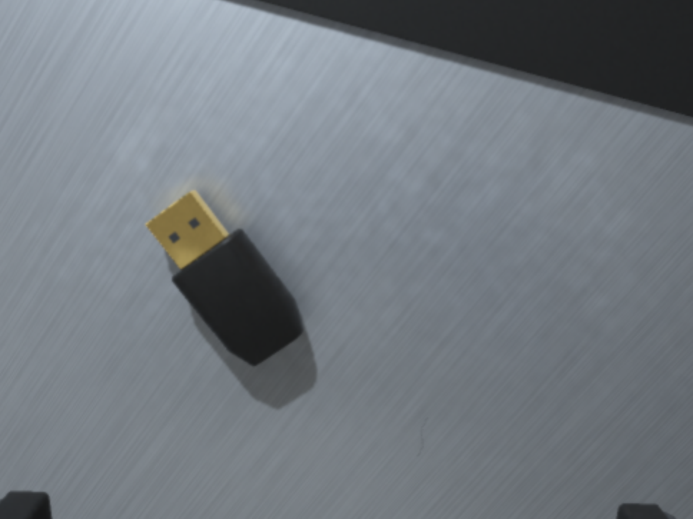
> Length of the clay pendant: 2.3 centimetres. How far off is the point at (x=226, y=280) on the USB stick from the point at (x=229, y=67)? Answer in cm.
4.4 centimetres
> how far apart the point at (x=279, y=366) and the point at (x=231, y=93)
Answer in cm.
6.2 centimetres
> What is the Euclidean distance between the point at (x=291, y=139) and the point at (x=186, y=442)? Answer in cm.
7.7 centimetres
